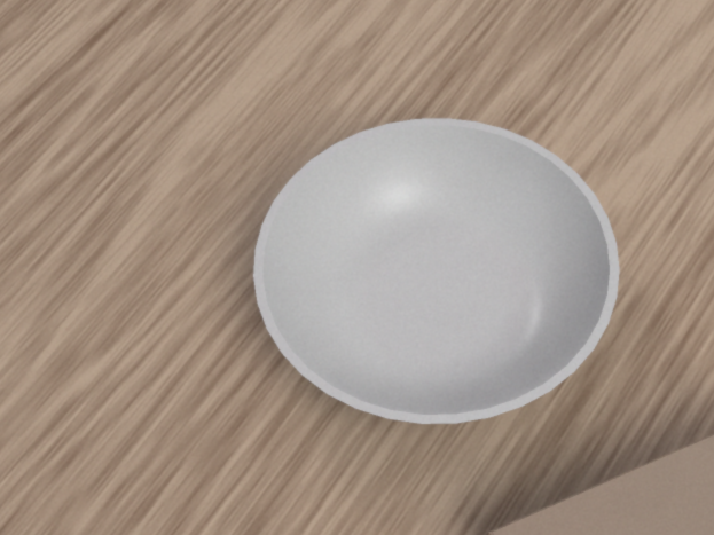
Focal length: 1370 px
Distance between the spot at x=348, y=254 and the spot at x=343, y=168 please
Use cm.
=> 2.9 cm
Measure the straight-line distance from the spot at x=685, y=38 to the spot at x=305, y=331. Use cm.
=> 19.4 cm
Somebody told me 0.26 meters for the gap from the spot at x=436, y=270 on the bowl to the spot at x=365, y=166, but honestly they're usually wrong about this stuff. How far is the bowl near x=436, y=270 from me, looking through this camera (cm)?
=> 46.2 cm
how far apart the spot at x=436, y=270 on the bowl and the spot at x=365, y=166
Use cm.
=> 4.3 cm
